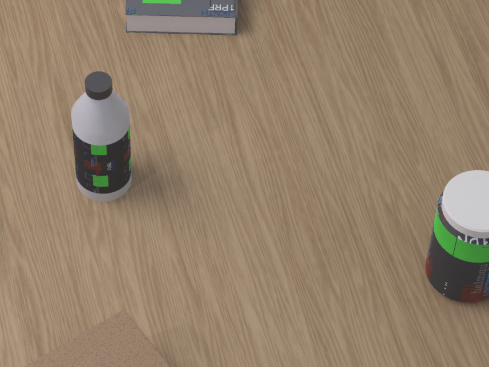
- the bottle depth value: 1.95 meters.
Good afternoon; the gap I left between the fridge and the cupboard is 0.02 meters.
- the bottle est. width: 0.06 meters.
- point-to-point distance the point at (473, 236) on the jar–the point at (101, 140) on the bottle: 0.42 meters.
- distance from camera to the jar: 1.86 meters.
